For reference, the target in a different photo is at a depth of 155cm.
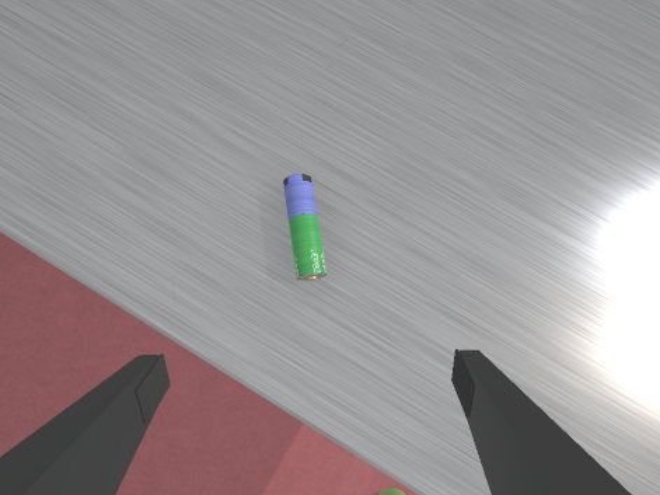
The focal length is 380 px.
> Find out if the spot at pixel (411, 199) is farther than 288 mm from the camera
no
